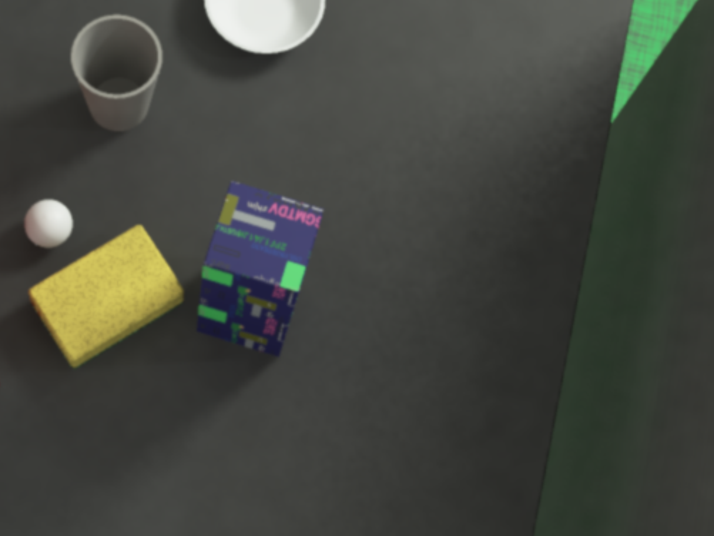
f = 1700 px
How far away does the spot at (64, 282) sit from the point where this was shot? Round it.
1.4 meters
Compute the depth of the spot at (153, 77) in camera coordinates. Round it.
1.4 meters
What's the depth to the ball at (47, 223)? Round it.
1.4 meters
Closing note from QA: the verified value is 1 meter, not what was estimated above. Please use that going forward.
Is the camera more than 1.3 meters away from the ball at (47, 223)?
no
